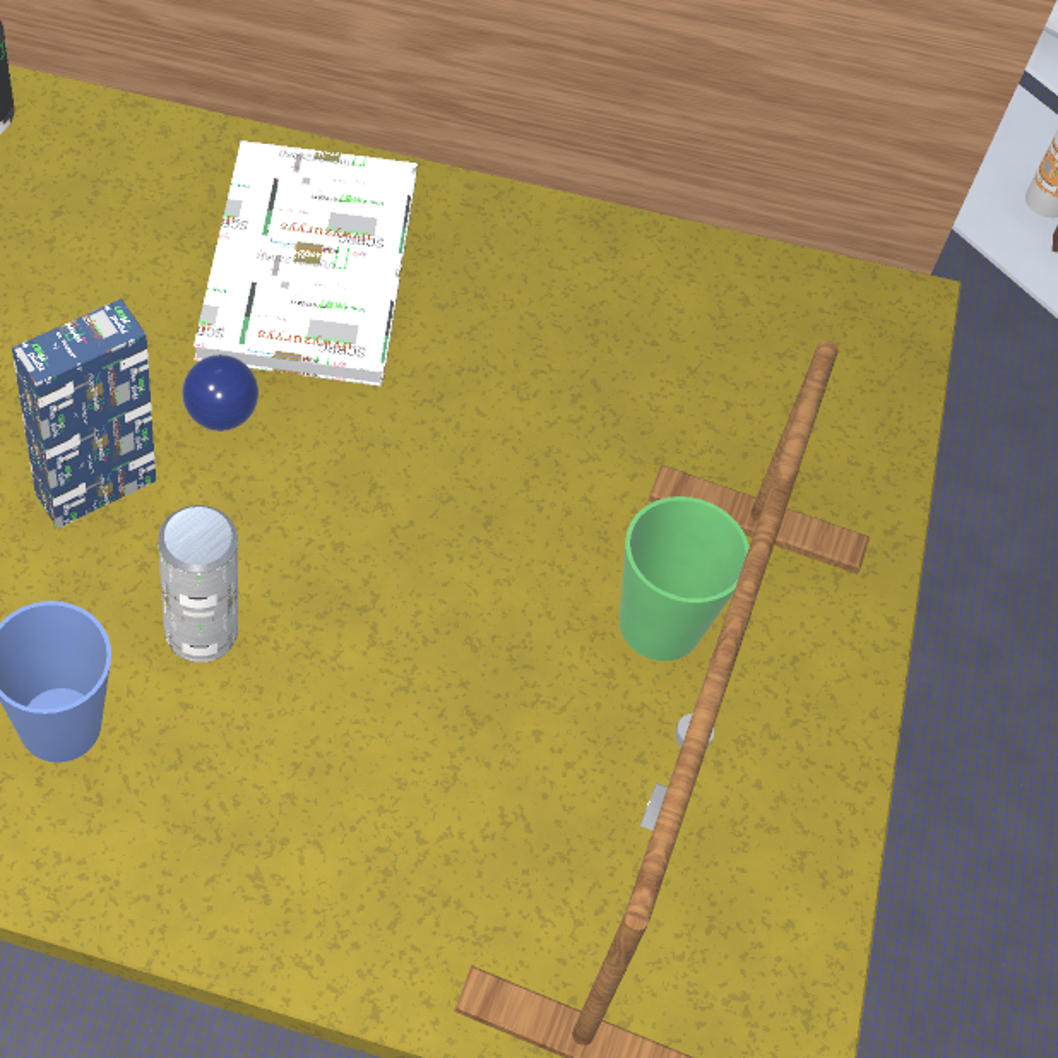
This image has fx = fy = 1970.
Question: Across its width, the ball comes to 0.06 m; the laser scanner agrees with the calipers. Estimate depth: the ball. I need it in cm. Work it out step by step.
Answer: Actual size ≈ 6.0 cm (as stated)
Edges: (184, 392), (257, 392)
Size in the image = 257 - 184 = 73 px
Depth = focal length · actual size / size in the image = 1970 · 6.0 / 73 = 161.9 cm
